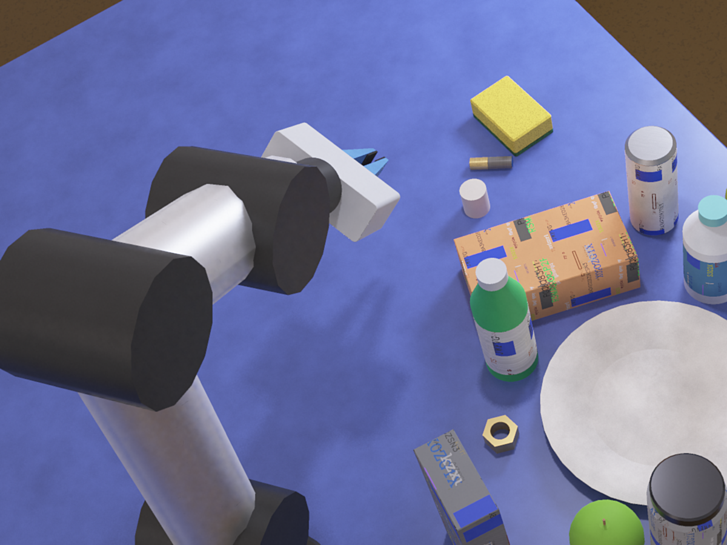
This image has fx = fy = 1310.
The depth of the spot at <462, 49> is 1.67 m.
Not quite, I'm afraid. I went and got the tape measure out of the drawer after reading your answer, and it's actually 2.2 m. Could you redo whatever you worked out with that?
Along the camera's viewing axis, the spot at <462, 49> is 2.2 m out.
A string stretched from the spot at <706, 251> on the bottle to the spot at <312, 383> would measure 0.58 m.
